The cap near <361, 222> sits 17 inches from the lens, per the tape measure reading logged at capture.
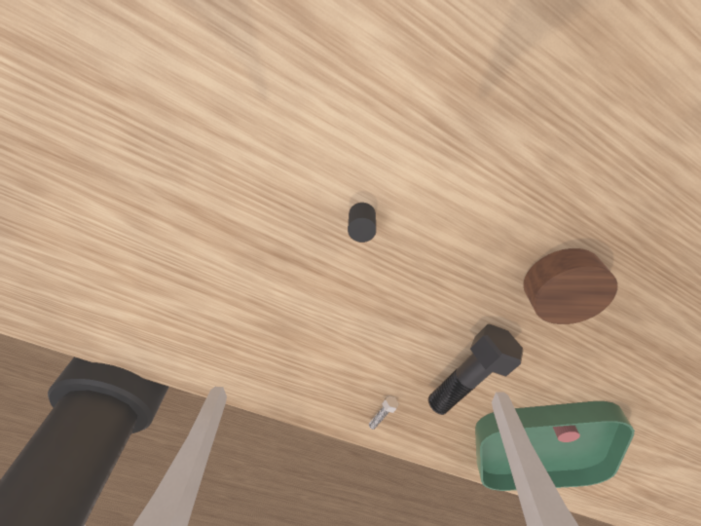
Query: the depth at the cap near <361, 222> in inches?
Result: 17 inches
